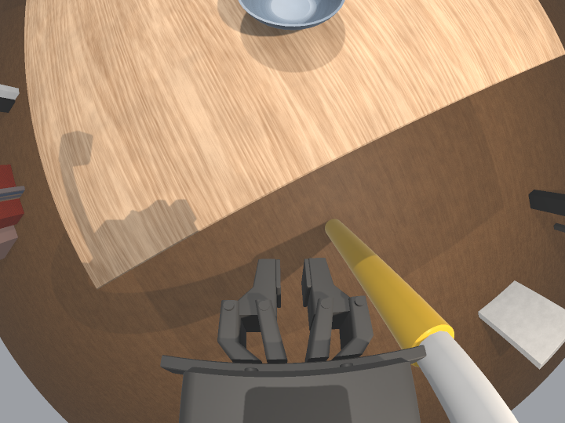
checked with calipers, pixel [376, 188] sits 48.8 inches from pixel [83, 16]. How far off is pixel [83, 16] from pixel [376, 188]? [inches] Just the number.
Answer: 48.8
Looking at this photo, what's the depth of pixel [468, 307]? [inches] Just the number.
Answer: 50
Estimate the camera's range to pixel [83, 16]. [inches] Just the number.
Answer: 9.5
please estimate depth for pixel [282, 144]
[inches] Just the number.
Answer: 11.1
